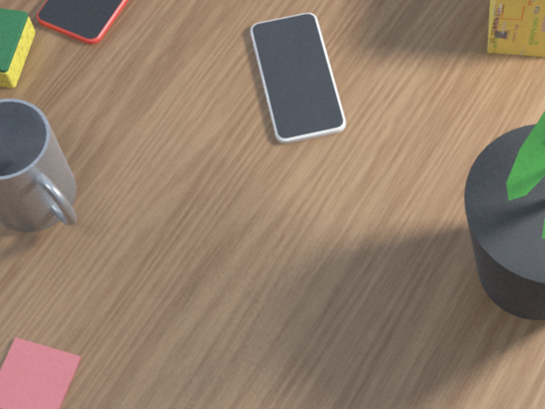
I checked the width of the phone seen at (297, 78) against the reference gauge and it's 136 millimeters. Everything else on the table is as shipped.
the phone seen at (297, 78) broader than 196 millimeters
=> No
